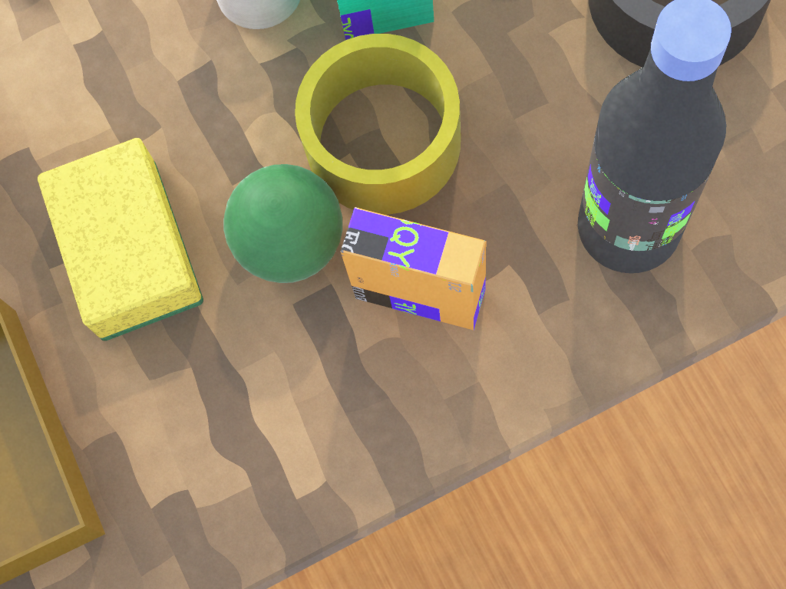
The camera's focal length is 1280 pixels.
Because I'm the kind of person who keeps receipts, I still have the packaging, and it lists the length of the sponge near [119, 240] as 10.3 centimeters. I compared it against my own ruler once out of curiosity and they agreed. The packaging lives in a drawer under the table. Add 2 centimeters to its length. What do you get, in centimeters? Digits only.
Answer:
12.3
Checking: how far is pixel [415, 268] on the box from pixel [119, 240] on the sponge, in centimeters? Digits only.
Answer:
18
